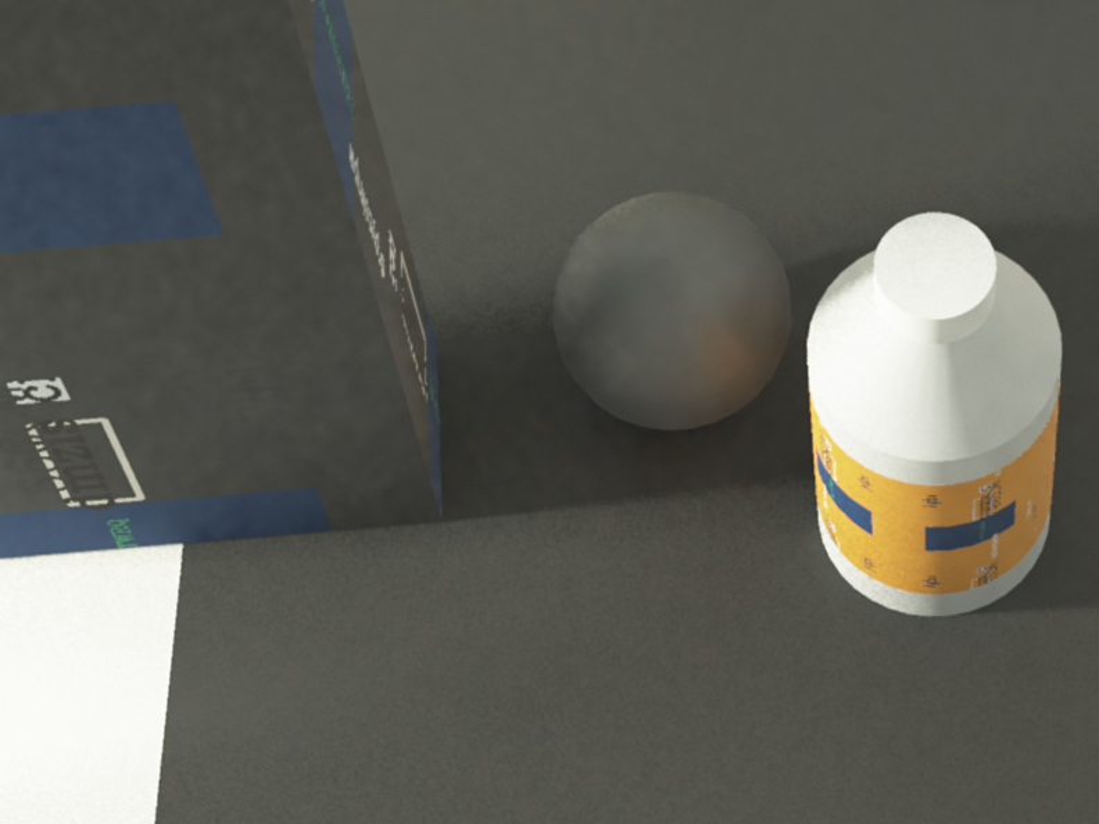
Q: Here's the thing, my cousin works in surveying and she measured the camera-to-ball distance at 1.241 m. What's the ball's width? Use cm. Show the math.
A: Distance from the camera ≈ 124.1 cm (from the question)
Edge pixels: (552, 310), (790, 310)
Size in pixels = 790 − 552 = 238 px
Focal length ≈ 3400 px
True size = distance from the camera × size in pixels ÷ focal length = 124.1 × 238 ÷ 3400 = 8.7 cm
